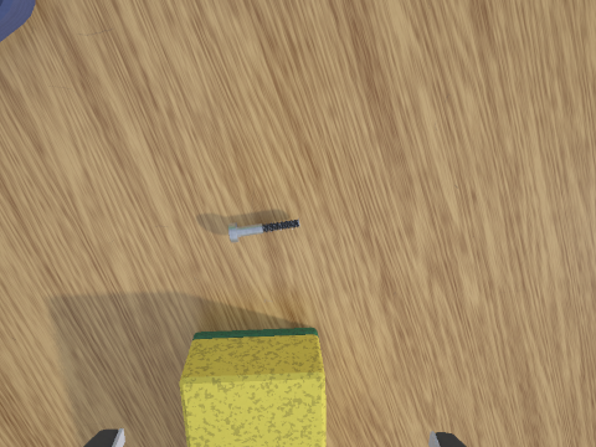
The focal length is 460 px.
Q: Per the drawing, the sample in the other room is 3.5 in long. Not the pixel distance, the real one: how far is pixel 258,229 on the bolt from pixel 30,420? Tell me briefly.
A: Around 6.8 in.
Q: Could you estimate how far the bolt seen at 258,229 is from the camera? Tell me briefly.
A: It's about 8.4 in away.
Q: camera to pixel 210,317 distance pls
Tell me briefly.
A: It's roughly 9.3 in from the lens.
